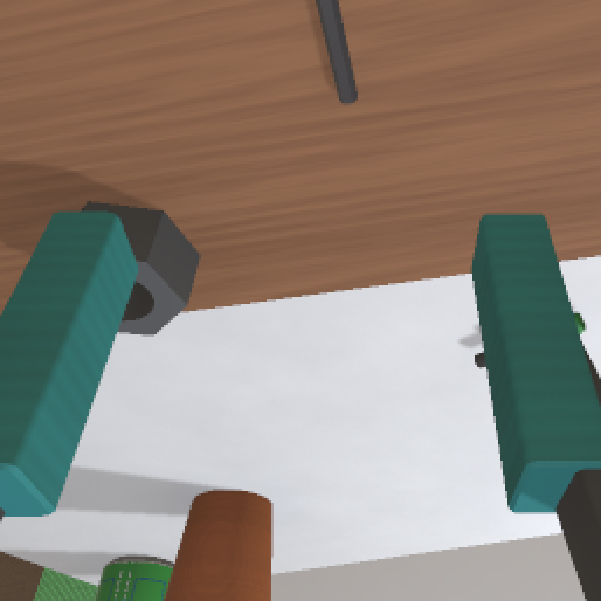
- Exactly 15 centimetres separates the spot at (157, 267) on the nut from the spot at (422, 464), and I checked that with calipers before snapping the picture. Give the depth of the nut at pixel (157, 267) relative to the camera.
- 13.6 centimetres.
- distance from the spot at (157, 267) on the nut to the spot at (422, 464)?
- 15 centimetres.
